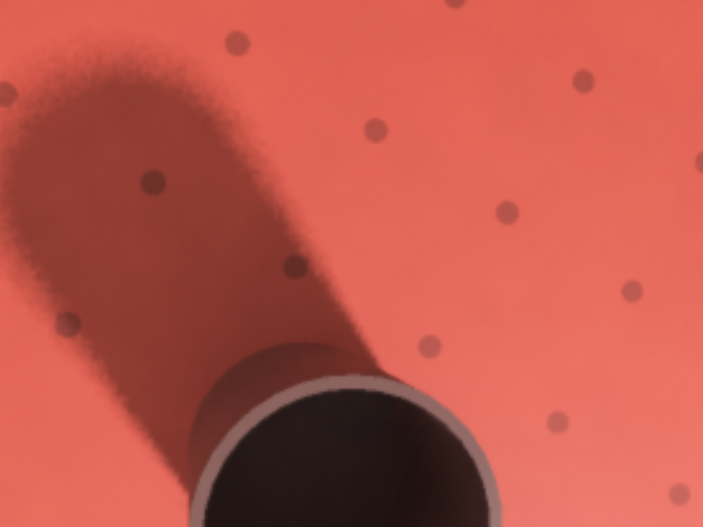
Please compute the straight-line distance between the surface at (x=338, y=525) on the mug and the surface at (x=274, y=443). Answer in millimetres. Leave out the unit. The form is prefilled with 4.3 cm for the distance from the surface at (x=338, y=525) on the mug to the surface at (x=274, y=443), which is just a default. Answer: 33
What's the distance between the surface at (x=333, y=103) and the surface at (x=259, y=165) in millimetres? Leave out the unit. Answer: 30
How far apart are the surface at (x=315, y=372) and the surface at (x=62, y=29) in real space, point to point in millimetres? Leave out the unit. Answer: 149
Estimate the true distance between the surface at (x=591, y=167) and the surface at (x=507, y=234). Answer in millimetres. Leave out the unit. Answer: 36
